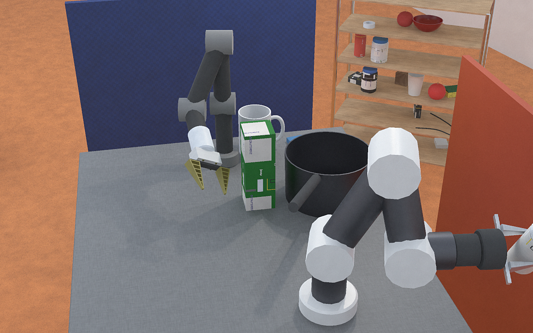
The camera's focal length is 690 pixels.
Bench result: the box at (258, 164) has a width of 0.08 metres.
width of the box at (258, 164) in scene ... 0.08 metres.
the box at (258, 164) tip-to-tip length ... 0.22 metres.
